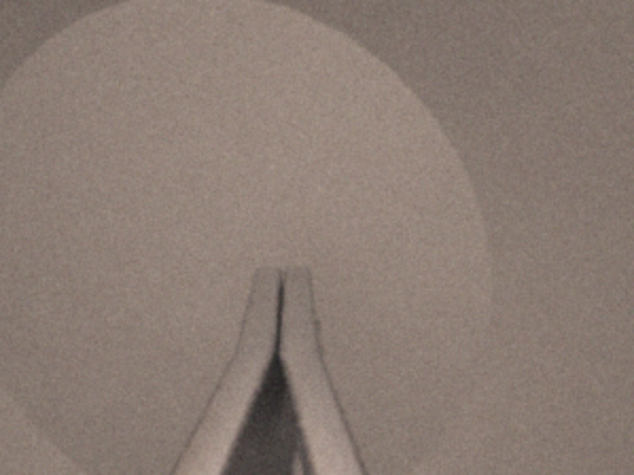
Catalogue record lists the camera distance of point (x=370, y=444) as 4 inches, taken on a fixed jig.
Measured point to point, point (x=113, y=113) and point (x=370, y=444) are 3.2 inches apart.
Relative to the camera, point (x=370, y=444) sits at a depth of 4 inches.
